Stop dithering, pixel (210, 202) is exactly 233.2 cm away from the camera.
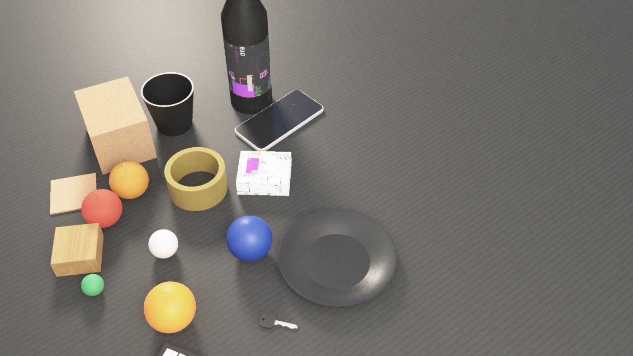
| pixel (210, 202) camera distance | 233.2 cm |
